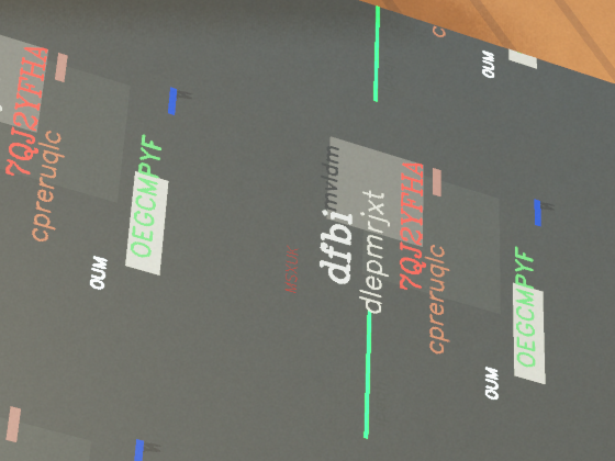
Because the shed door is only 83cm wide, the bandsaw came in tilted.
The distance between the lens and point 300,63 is 44cm.
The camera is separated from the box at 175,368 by 39cm.
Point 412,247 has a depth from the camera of 43cm.
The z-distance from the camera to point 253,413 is 39cm.
